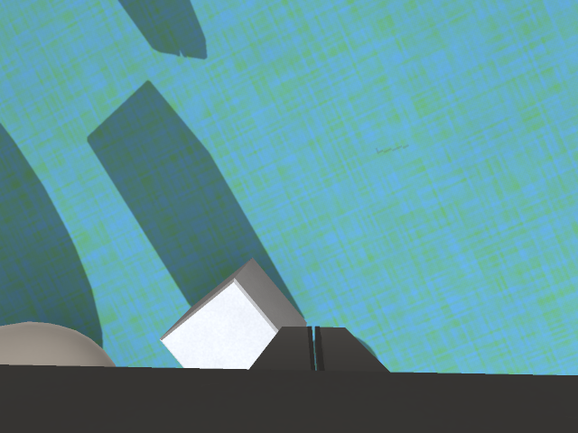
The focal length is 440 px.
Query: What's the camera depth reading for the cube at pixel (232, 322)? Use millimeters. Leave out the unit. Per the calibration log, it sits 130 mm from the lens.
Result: 130
